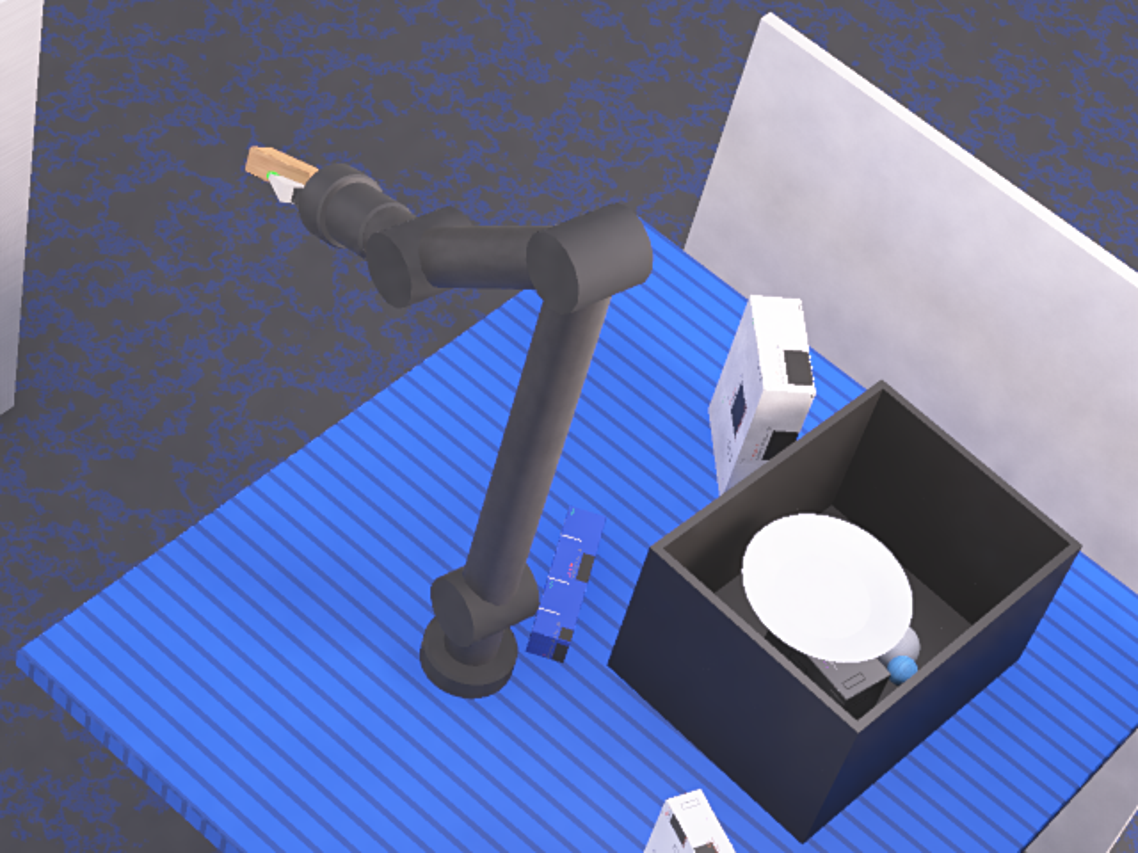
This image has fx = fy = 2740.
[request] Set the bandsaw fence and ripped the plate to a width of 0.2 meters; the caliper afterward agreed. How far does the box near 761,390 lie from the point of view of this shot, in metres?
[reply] 3.3 meters
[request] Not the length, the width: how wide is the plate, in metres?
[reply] 0.2 meters
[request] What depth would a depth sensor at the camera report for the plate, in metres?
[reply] 3.2 meters
